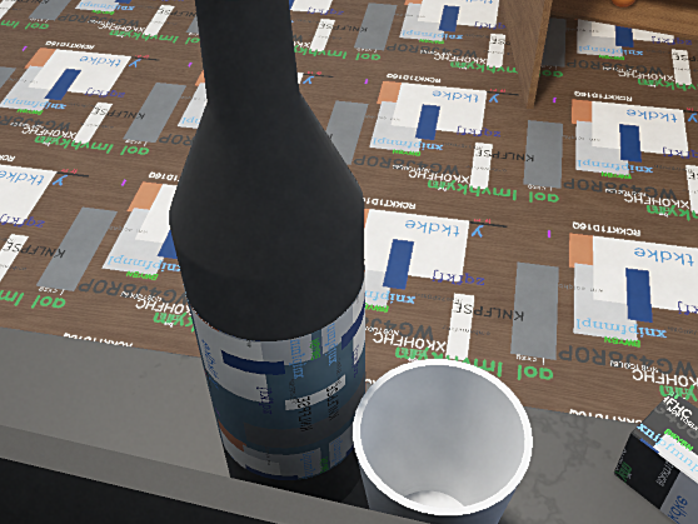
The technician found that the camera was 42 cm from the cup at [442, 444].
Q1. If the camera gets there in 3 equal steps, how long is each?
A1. 14 cm.

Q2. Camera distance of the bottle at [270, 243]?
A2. Approx. 29.8 cm.

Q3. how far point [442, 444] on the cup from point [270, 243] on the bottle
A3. Approx. 17.3 cm.

